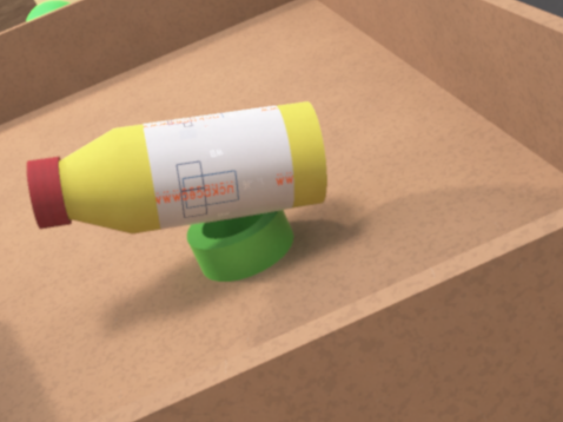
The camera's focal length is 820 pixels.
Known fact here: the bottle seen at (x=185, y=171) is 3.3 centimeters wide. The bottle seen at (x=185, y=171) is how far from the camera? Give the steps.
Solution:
Actual size = 3.3 cm (your figure)
Edges: (168, 120), (185, 226)
Size in pixels = √((185 − 168)² + (226 − 120)²) = 107 px
Distance from the camera = focal length × actual size / size in pixels = 820 × 3.3 / 107 = 25.3 cm
